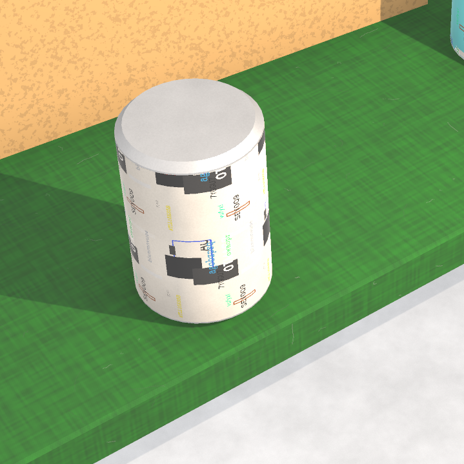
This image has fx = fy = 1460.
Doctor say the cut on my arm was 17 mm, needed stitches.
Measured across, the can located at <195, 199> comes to 72 mm.
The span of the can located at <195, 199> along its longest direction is 126 mm.
